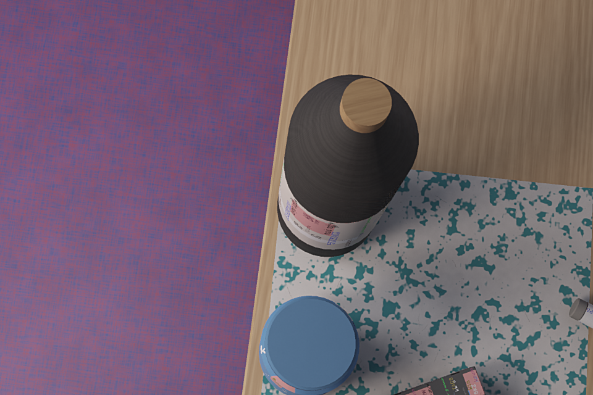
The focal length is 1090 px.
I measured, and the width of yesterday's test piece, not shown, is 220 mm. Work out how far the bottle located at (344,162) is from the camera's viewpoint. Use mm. 692 mm
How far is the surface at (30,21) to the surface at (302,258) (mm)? 855 mm
